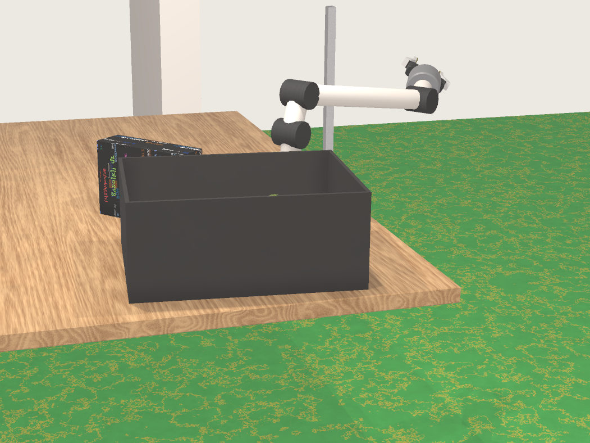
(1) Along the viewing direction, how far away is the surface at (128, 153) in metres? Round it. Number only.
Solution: 2.2
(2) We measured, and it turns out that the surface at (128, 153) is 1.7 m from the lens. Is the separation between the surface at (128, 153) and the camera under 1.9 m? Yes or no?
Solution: Yes.
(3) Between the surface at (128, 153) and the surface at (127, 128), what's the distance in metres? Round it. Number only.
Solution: 0.7
